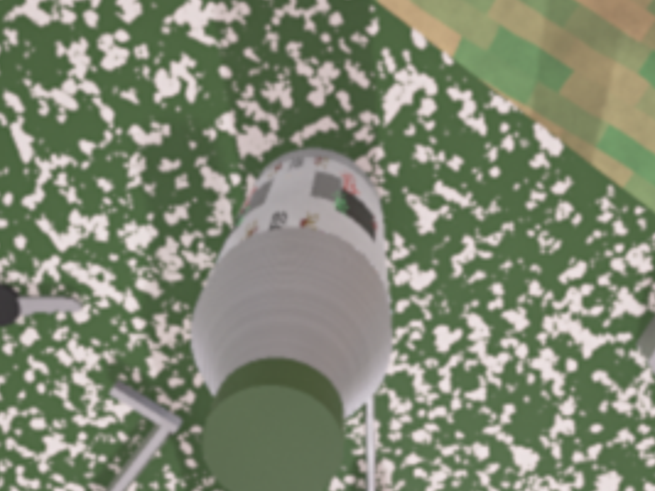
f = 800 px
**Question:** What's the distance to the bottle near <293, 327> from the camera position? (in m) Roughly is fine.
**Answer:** 0.19

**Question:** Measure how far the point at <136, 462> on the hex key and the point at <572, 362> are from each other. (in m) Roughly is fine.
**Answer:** 0.2

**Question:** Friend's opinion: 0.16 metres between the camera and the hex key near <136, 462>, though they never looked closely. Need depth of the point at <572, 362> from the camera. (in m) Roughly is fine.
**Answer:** 0.34

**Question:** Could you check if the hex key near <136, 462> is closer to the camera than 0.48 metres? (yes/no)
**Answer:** yes

